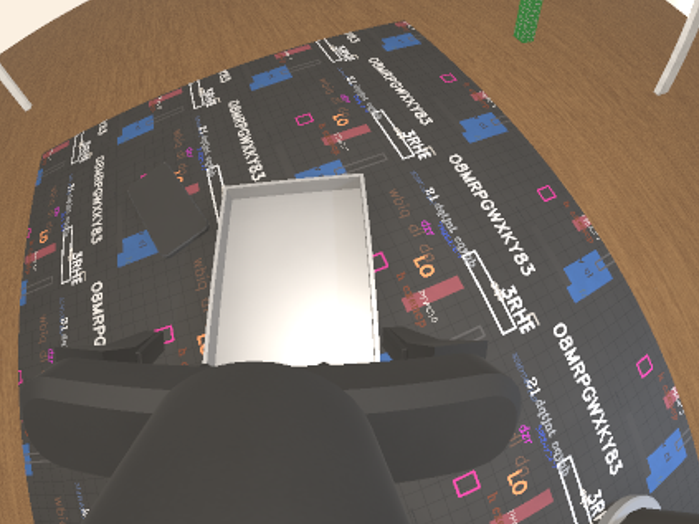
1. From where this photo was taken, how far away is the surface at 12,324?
1.08 metres
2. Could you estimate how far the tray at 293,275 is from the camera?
0.39 metres
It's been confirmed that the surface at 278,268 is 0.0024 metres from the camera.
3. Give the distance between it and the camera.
Roughly 0.39 metres. The 0.0024 metres figure must have the wrong number or unit.
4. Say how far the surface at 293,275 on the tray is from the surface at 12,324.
1.5 metres
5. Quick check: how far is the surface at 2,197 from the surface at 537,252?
2.36 metres
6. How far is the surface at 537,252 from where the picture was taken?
0.39 metres
